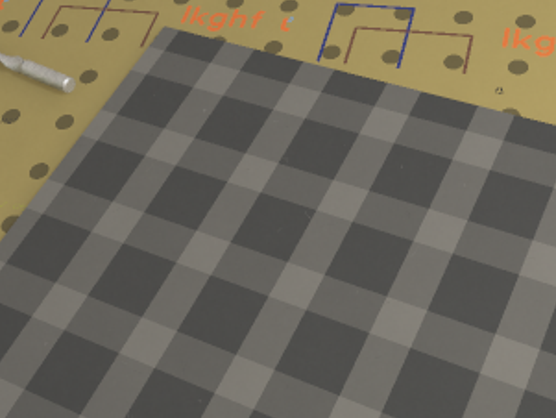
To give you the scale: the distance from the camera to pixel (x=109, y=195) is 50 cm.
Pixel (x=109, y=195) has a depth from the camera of 50 cm.
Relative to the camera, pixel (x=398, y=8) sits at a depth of 55 cm.
